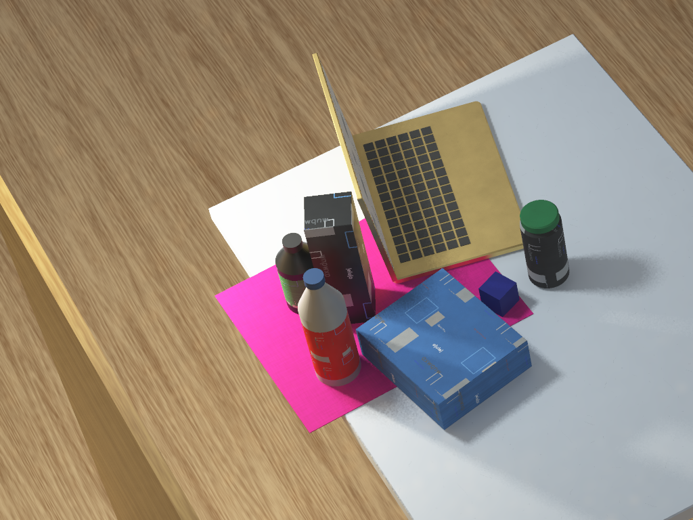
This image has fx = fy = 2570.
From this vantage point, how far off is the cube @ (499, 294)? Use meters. 3.8
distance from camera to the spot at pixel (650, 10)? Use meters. 5.41
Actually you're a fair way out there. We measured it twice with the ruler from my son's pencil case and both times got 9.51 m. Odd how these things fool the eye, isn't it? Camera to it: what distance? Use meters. 9.51
